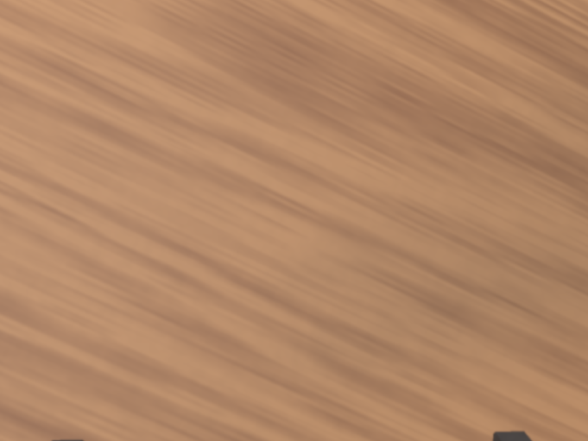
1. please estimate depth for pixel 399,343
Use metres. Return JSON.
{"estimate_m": 0.199}
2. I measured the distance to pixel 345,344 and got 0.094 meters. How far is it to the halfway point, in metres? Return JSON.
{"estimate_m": 0.047}
